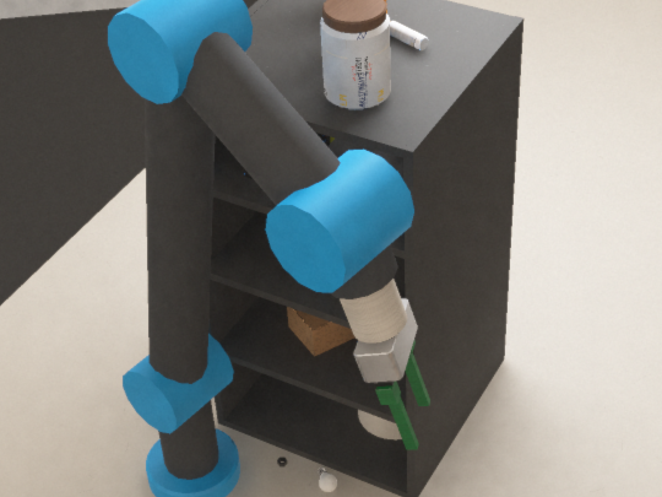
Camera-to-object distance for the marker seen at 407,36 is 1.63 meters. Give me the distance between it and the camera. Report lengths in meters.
1.63
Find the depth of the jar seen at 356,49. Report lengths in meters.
1.48
